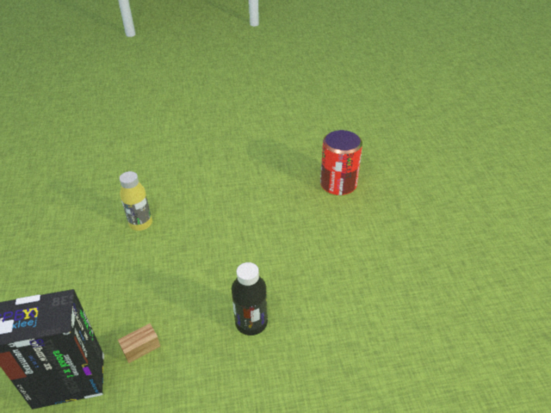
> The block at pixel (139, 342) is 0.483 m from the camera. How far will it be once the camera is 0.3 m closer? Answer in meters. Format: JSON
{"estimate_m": 0.183}
